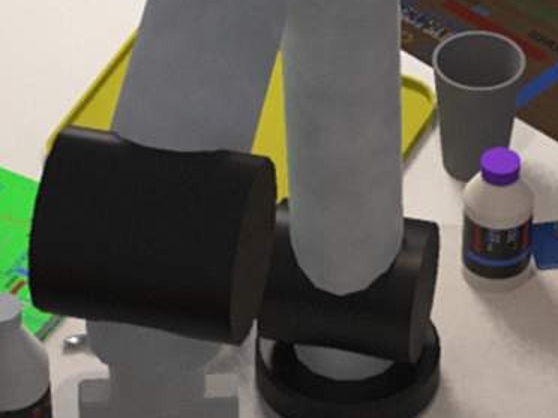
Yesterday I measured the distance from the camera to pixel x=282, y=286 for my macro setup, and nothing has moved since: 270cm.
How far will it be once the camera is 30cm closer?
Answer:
240cm
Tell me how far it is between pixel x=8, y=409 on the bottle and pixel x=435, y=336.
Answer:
36cm
